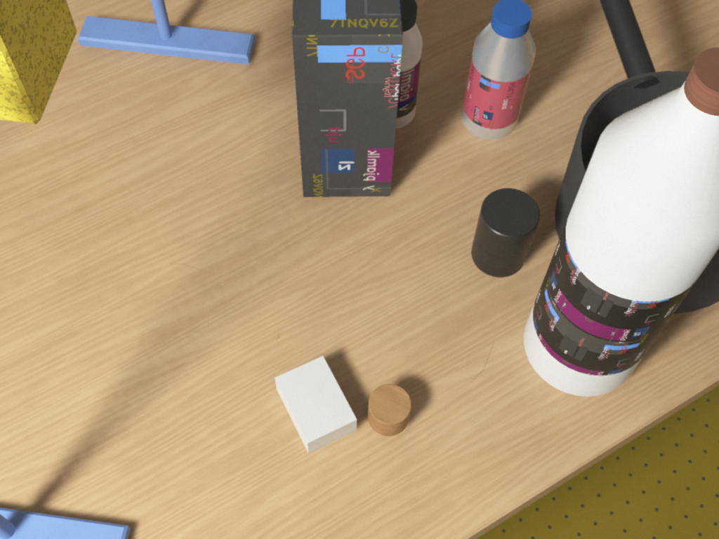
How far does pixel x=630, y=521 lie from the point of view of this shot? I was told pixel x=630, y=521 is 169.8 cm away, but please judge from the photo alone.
141.4 cm.
